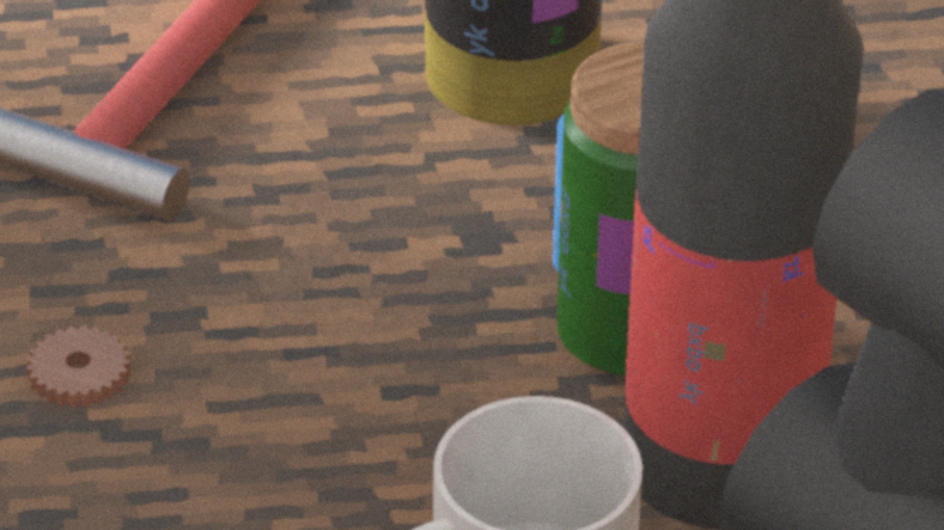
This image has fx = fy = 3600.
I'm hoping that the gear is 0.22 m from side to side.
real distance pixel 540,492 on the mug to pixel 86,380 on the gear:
0.22 m
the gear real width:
0.05 m
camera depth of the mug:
1.57 m
